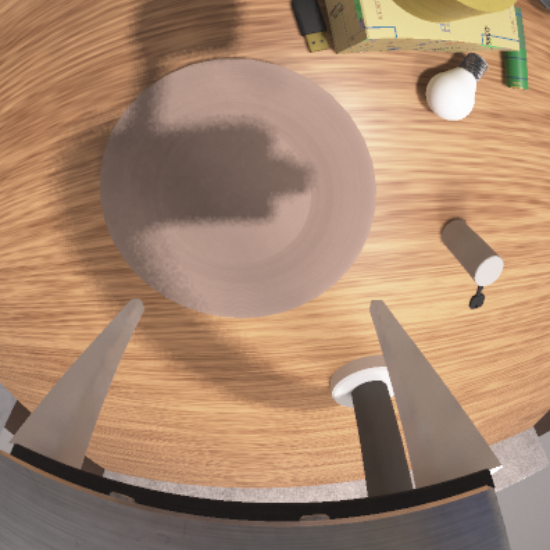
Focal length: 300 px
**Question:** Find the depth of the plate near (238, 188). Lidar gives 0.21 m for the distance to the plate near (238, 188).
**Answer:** The distance between the lens and the plate near (238, 188) is 0.21 m.

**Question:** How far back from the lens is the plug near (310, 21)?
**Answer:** Along the camera's viewing axis, the plug near (310, 21) is 0.14 m out.

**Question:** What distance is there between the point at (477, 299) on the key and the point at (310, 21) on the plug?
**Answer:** The point at (477, 299) on the key and the point at (310, 21) on the plug are 0.31 m apart.

